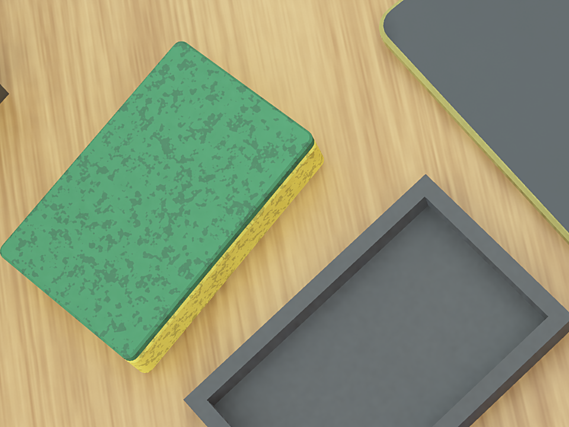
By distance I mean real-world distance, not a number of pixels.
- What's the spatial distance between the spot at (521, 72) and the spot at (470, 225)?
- 68 millimeters
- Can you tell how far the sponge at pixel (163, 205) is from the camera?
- 639 millimeters
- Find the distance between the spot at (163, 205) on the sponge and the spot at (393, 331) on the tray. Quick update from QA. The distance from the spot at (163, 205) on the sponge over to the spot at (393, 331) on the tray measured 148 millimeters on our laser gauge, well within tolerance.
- 148 millimeters
